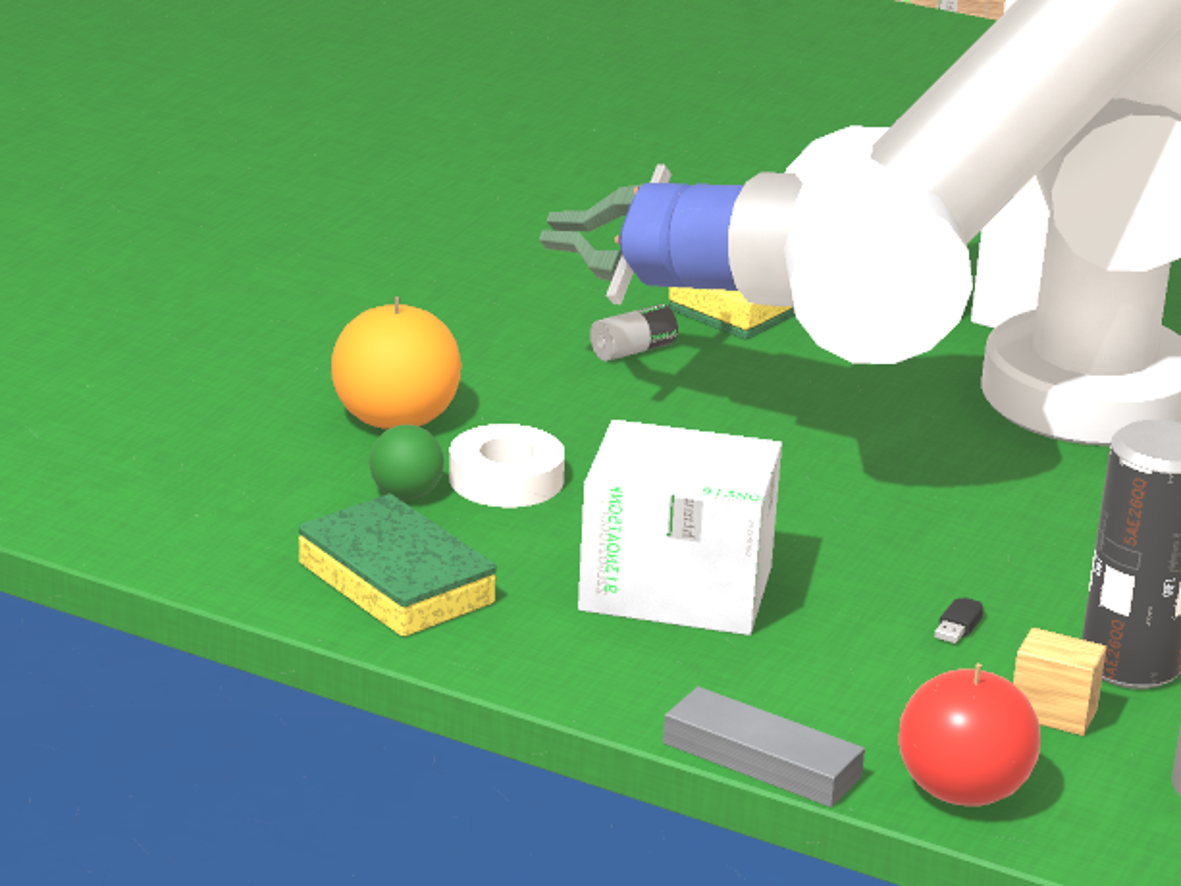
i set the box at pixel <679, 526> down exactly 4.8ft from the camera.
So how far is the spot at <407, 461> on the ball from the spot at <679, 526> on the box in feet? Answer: 0.6
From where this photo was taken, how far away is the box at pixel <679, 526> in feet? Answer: 4.8
